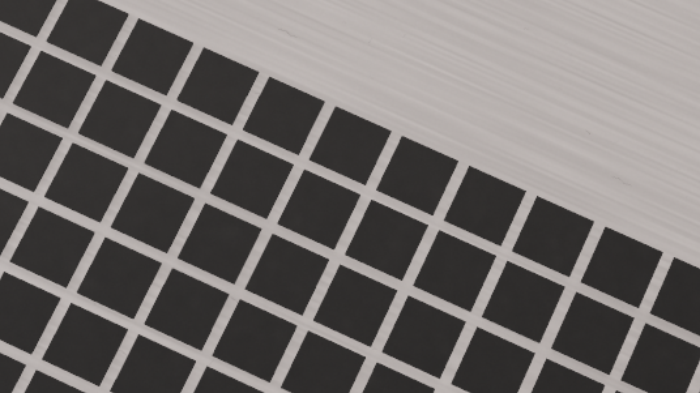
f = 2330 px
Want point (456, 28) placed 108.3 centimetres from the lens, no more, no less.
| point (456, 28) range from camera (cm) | 61.3 |
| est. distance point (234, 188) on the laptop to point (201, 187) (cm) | 0.8 |
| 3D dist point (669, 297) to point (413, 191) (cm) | 7 |
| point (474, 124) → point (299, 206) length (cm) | 5.1 |
